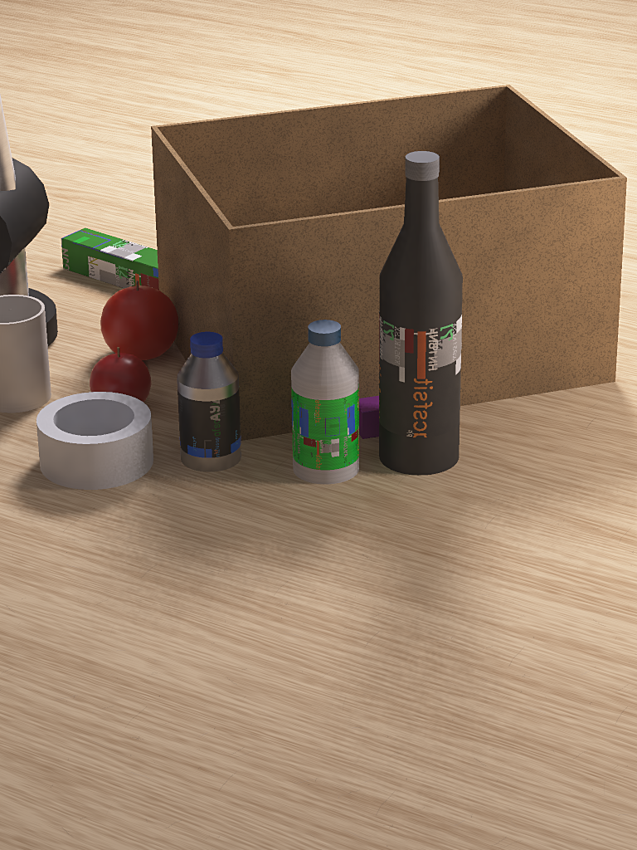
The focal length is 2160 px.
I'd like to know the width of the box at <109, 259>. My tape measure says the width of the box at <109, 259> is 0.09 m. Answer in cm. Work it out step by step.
True span = 9.0 cm (given)
There's nothing to calculate: the width is 9.0 cm.
